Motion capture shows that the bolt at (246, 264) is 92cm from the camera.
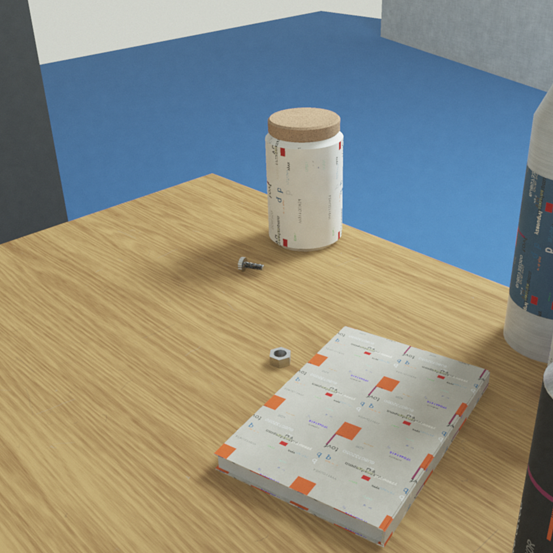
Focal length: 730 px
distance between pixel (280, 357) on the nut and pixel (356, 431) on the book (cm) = 13.9
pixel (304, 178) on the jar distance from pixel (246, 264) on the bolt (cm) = 13
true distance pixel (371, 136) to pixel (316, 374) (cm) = 369.5
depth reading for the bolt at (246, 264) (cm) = 92
